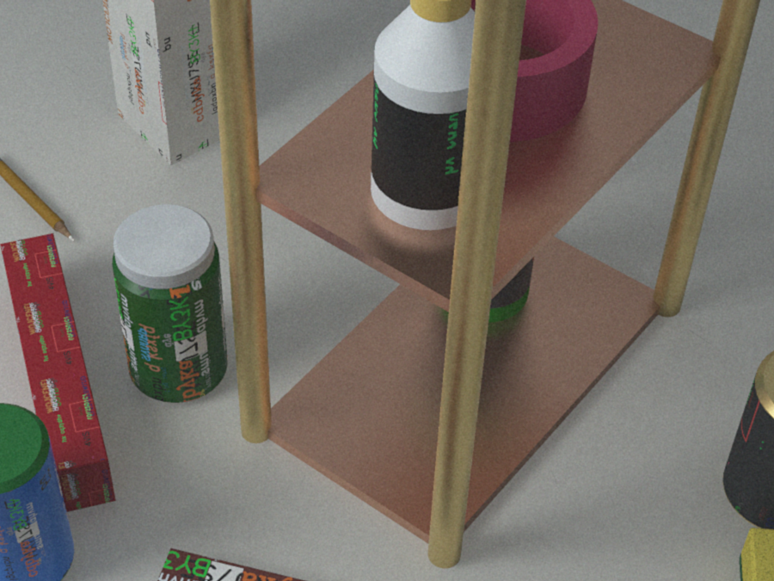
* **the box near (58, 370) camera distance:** 104.4 cm
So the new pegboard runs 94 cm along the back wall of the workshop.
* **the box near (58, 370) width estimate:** 3.8 cm
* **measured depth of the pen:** 120.1 cm
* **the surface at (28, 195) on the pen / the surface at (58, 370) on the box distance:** 21.1 cm
